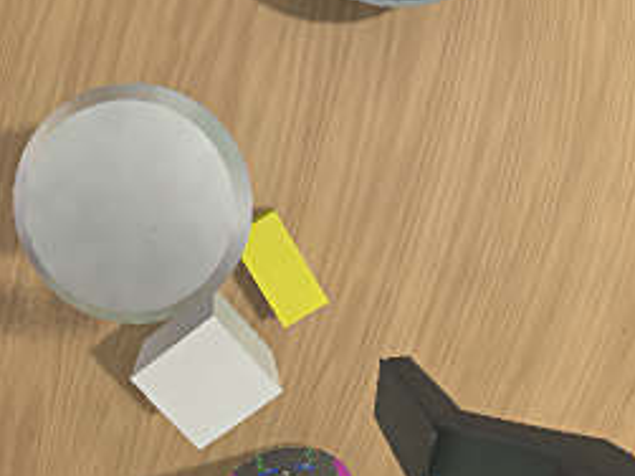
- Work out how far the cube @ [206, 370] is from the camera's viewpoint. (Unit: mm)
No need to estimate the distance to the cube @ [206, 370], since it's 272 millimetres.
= 272
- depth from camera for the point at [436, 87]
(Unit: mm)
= 326
